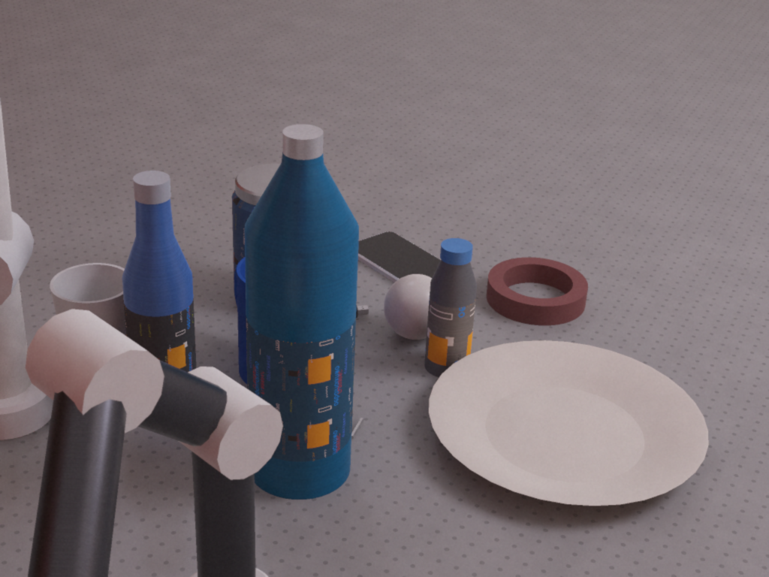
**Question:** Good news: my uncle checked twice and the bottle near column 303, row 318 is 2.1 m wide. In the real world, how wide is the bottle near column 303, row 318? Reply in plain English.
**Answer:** That 2.1 m doesn't fit this picture. I'd estimate 0.085 m.

